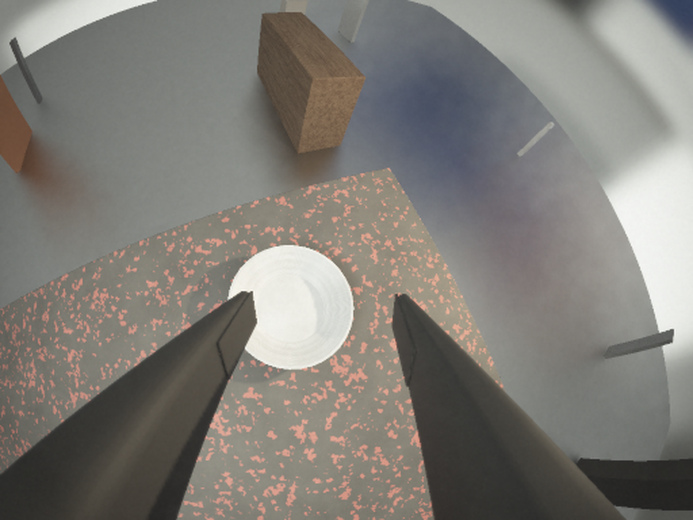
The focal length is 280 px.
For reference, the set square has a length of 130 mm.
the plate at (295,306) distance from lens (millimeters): 338
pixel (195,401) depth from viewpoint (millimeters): 64
